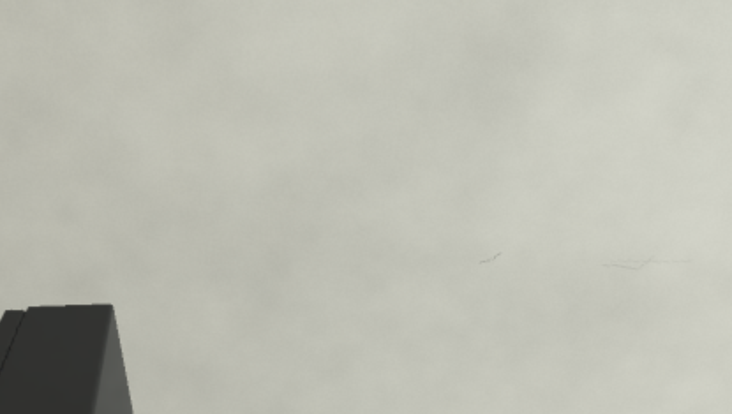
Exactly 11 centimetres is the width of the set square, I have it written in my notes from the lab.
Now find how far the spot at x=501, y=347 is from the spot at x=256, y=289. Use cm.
8.9 centimetres

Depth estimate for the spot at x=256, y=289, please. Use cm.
31.1 centimetres

